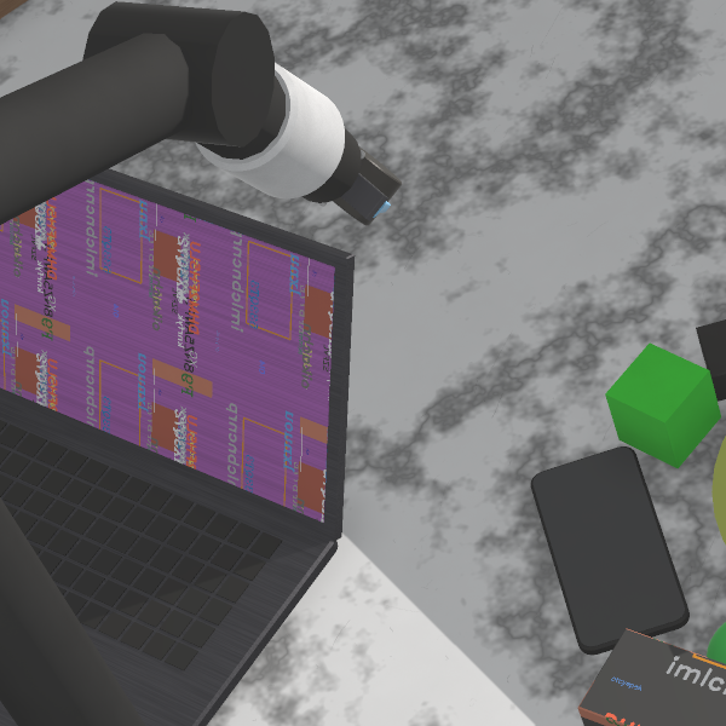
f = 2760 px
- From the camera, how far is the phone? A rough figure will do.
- 174 centimetres
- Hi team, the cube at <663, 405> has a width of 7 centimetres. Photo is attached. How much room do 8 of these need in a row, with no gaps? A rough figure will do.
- 56 centimetres
